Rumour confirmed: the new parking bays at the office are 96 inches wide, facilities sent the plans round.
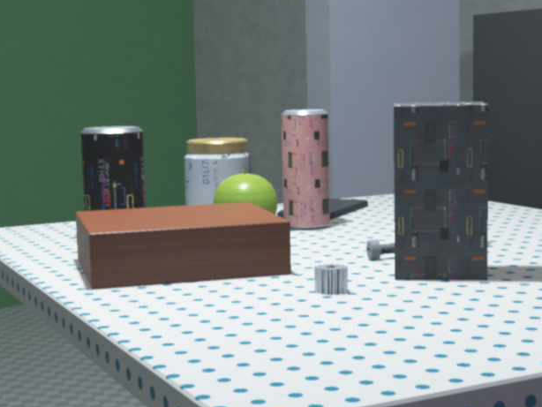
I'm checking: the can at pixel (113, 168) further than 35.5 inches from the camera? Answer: Yes.
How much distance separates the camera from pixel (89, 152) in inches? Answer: Estimated at 42.3 inches.
